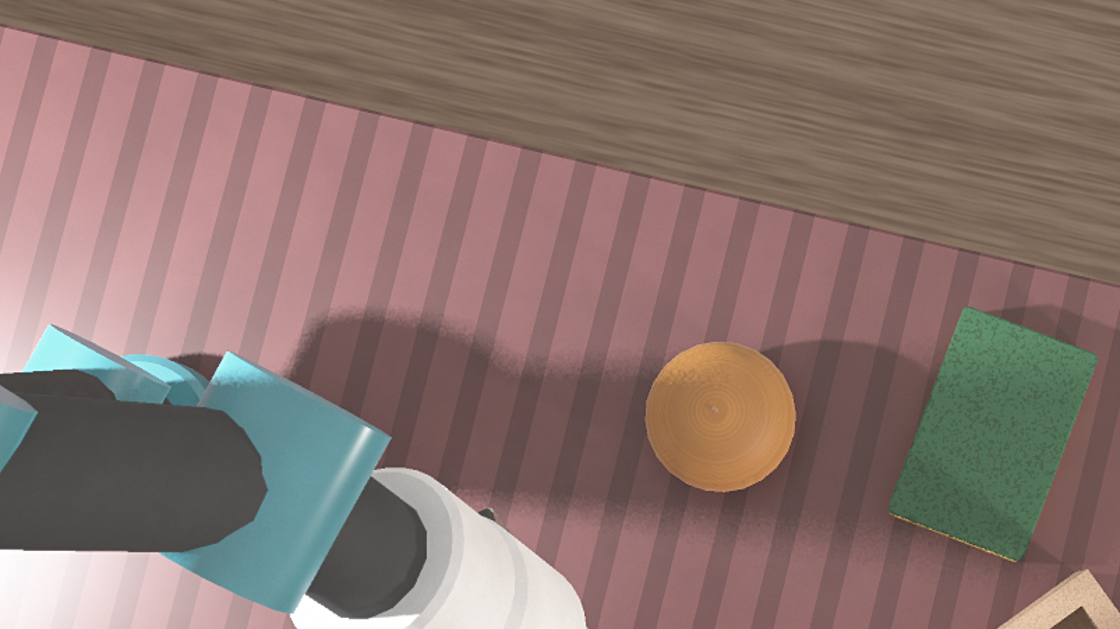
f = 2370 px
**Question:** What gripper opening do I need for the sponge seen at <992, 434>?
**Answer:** About 7.1 cm

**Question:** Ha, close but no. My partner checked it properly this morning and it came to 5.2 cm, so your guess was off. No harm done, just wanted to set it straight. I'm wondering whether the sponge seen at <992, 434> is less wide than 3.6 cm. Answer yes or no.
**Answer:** No

